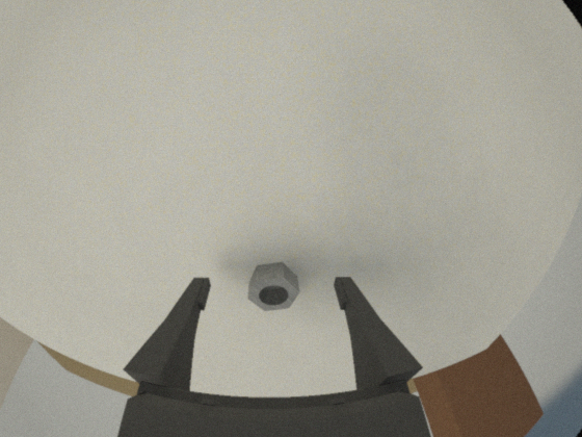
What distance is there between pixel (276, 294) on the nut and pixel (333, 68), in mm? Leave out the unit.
124
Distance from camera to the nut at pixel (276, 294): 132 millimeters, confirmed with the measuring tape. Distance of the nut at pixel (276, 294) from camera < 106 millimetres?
Nope.
